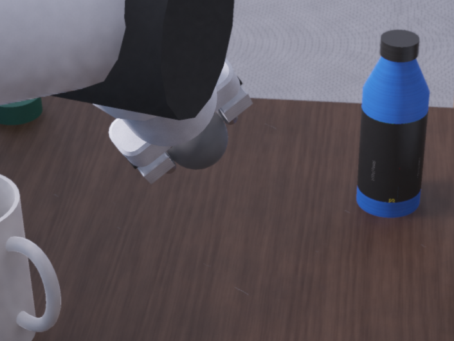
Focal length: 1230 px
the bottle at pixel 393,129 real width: 0.052m.
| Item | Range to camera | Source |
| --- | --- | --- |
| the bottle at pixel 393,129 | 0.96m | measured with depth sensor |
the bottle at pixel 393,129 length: 0.155m.
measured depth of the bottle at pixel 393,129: 0.96m.
